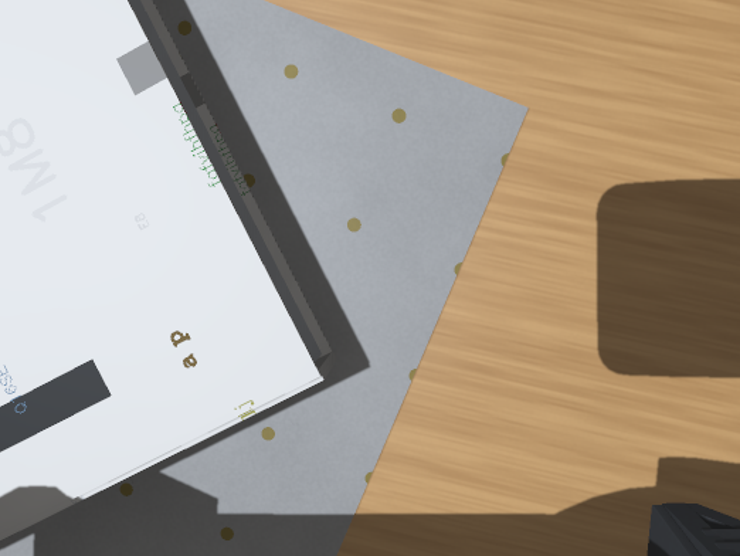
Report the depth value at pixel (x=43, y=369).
roughly 112 millimeters
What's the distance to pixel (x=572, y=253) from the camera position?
roughly 126 millimeters
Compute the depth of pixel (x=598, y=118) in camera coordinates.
roughly 125 millimeters
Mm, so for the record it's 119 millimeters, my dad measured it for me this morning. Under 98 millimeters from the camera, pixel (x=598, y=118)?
no
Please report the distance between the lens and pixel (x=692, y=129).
roughly 118 millimeters
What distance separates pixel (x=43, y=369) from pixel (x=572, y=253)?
roughly 94 millimeters
